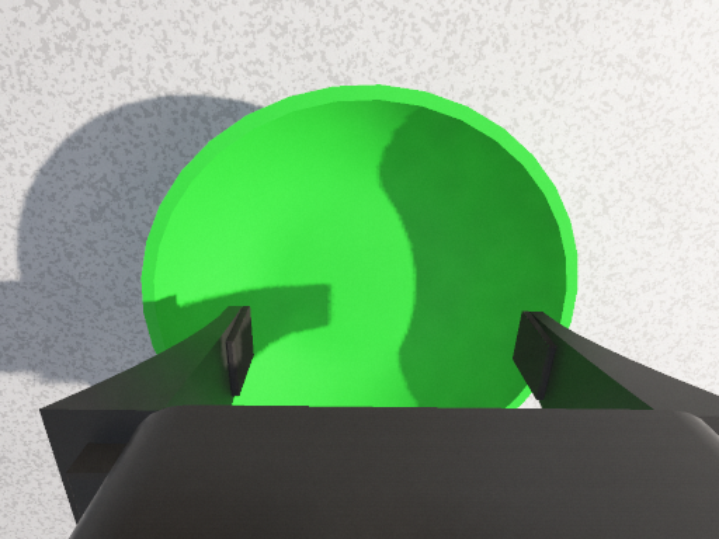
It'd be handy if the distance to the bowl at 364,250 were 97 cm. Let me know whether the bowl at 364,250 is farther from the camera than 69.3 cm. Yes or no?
No
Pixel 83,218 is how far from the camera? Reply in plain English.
It's roughly 12.6 cm from the lens.
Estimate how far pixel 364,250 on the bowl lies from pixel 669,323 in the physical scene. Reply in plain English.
Straight line: 11.1 cm.
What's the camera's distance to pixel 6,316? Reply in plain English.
Looks like 13.8 cm.
